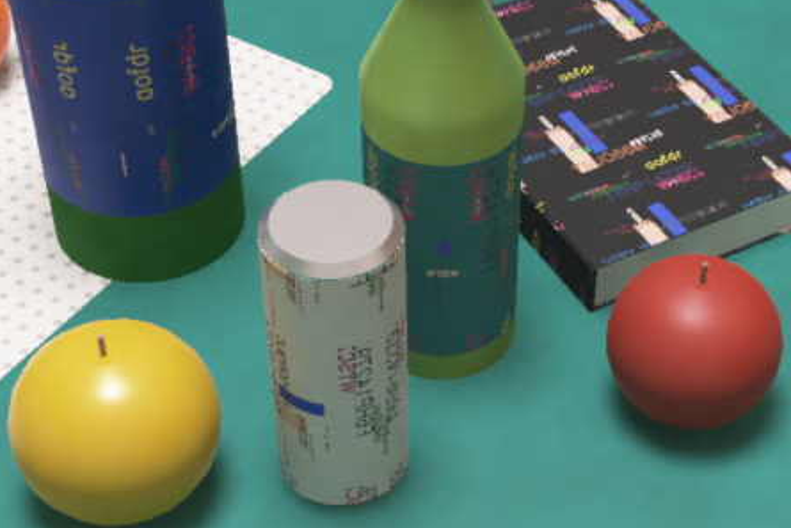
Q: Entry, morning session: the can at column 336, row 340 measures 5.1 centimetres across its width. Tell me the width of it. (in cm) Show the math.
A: Actual size: about 5.1 cm, as given
No estimate is needed, so the answer is 5.1 cm.
